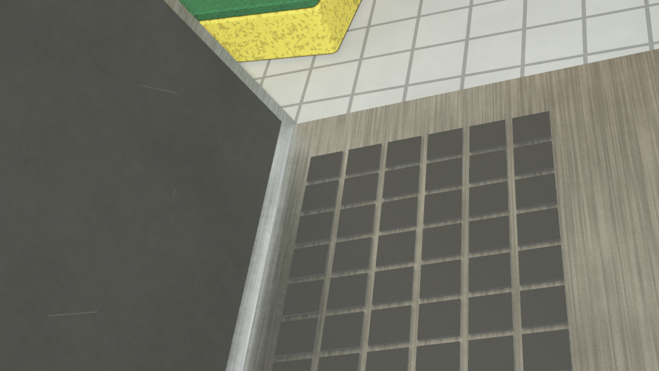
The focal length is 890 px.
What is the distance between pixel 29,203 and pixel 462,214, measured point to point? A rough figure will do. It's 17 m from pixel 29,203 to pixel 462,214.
17 m can't be right. It looks like about 17 cm.
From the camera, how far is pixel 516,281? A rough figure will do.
33 cm
